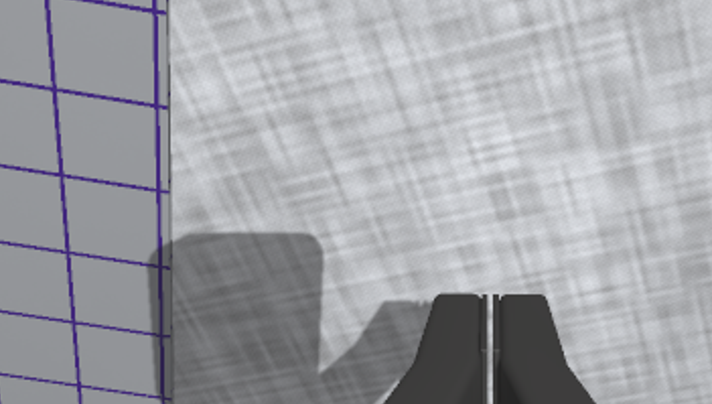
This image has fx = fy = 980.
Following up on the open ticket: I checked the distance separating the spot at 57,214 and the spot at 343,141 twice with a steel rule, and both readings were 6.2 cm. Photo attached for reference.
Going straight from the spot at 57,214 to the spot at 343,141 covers 6.2 cm.
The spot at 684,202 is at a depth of 18.6 cm.
